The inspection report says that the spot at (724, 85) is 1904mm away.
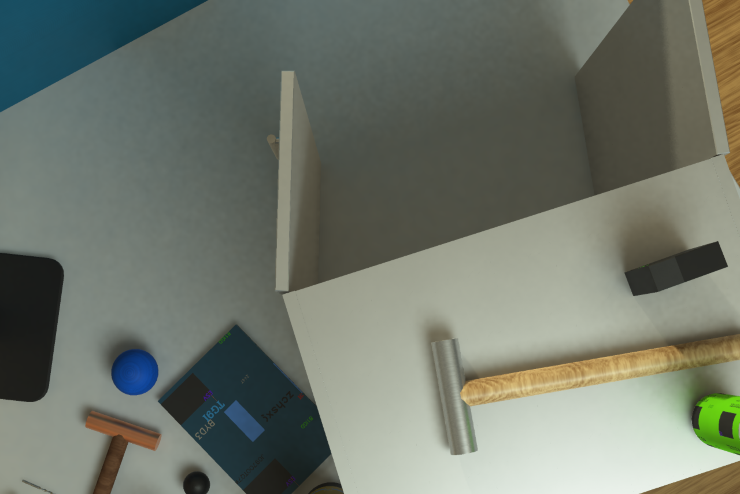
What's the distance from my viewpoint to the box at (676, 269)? About 687mm.
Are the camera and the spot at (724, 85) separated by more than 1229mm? Yes.
